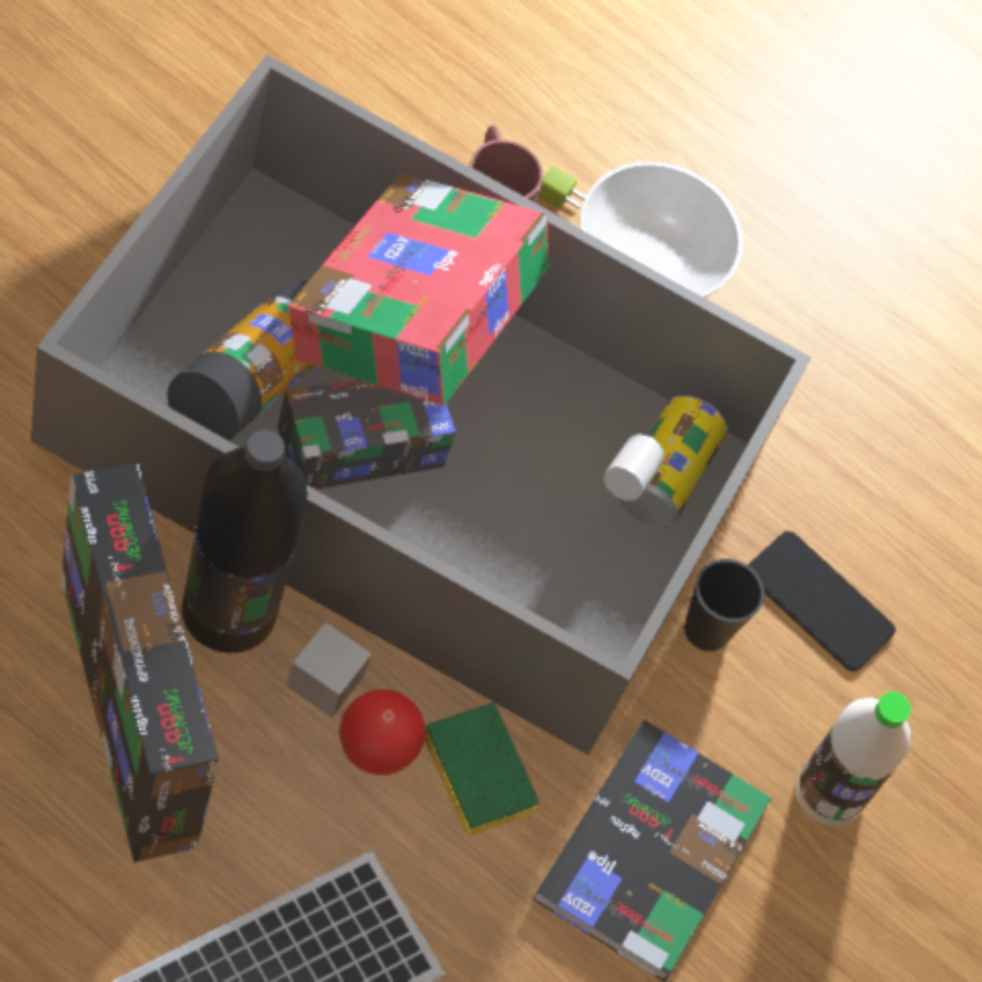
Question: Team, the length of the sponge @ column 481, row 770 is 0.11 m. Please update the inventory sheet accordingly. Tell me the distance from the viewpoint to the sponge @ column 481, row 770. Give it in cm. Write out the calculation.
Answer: Real size ≈ 11.0 cm (given)
Edge pixels: (457, 715), (505, 824)
Size in the image = √((505 - 457)² + (824 - 715)²) = 119 px
Focal length ≈ 2670 px
Distance from the camera = focal length × real size / size in the image = 2670 × 11.0 / 119 = 246.8 cm
